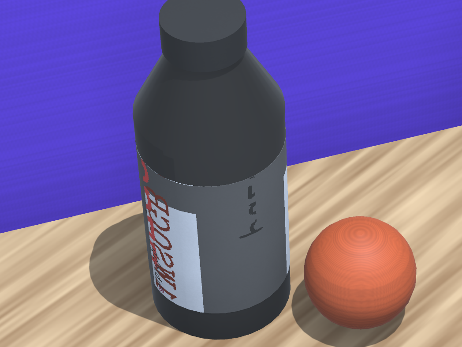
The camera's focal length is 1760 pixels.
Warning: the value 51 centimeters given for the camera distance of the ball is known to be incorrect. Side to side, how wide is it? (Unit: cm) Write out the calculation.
Distance from the camera ≈ 66.1 cm
Edges: (303, 272), (415, 272)
Apparent span = 415 - 303 = 112 px
Actual span = distance from the camera × apparent span / focal length = 66.1 × 112 / 1760 = 4.2 cm
